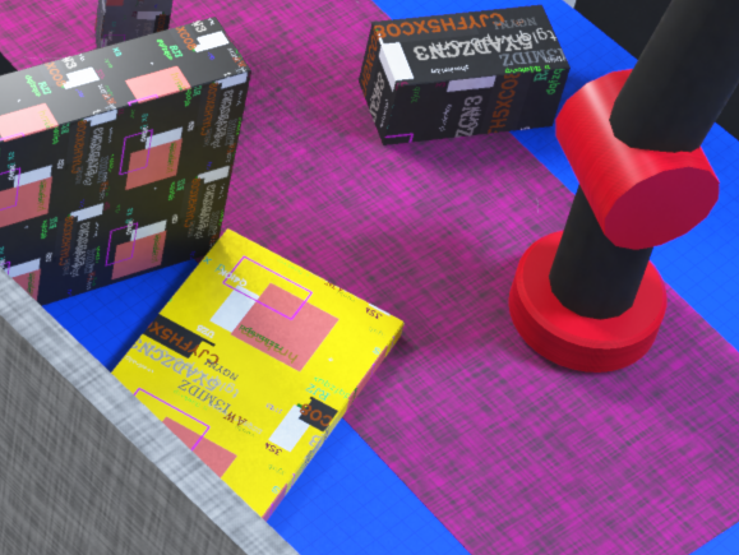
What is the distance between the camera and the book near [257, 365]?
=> About 2.02 meters.
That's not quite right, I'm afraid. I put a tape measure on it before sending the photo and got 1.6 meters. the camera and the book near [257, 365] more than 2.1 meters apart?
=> No.
